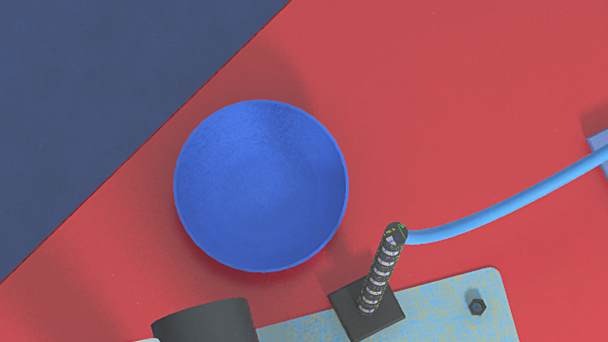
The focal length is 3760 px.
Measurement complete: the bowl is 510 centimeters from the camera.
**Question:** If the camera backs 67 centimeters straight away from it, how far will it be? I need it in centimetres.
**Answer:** 577

